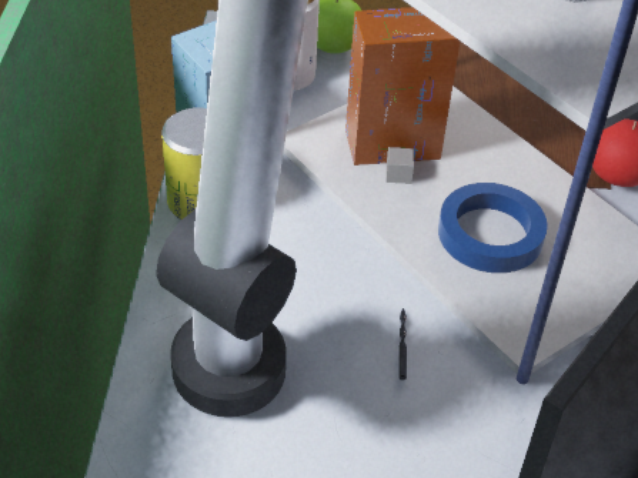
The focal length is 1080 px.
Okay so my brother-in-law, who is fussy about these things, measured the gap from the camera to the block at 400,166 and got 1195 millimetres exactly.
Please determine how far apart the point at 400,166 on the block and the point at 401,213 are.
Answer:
about 53 millimetres
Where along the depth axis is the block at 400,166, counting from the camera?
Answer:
1195 millimetres
